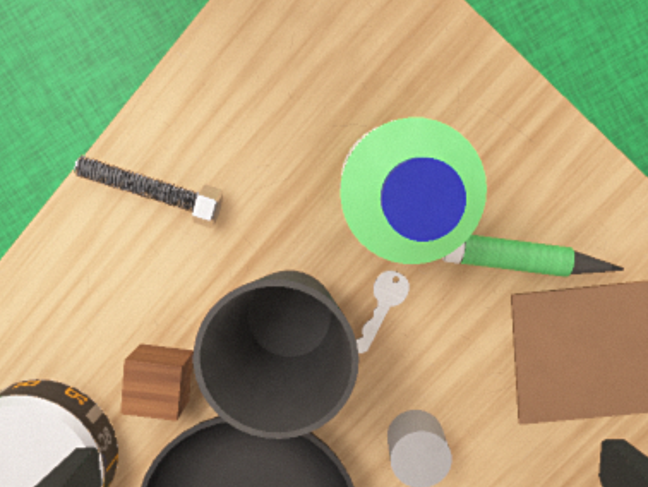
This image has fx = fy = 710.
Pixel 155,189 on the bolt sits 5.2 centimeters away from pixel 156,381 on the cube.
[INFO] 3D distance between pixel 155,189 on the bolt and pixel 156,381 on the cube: 5.2 centimeters
